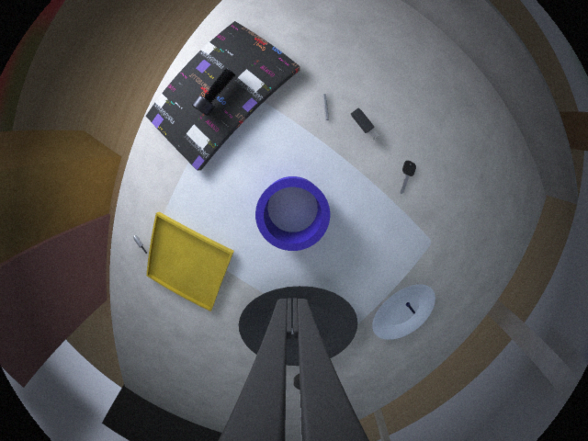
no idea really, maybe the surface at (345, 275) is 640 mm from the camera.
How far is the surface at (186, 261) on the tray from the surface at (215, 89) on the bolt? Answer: ~289 mm
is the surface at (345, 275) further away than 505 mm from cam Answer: no
